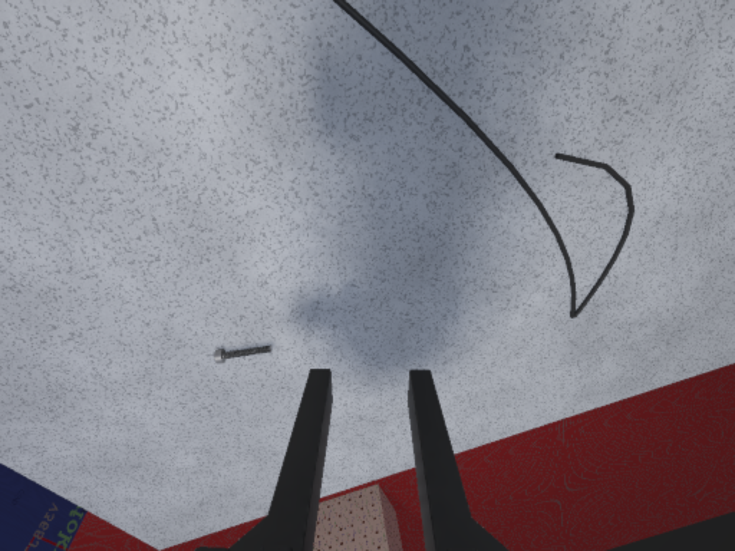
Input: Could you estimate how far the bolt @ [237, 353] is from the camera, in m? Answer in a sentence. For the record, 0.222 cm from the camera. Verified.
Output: That 0.222 cm doesn't fit this picture. I'd estimate 0.222 m.
